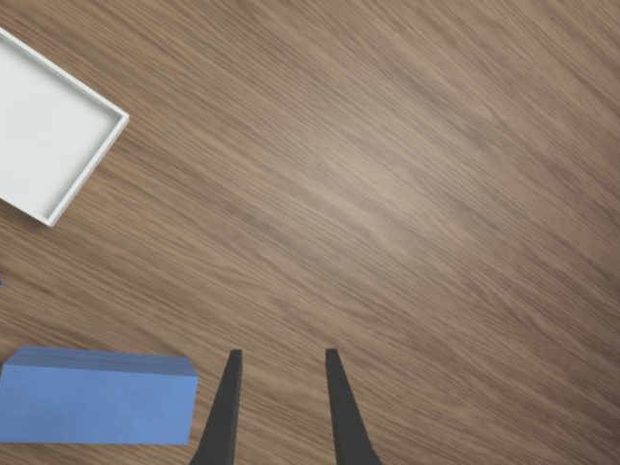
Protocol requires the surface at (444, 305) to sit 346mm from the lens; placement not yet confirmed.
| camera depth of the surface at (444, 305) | 381mm |
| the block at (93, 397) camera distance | 232mm |
